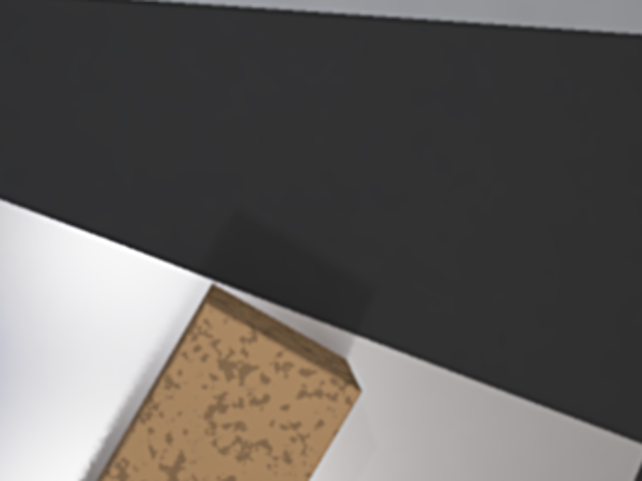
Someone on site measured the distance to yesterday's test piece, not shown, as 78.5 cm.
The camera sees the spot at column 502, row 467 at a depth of 35 cm.
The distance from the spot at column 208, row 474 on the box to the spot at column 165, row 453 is 1.5 cm.
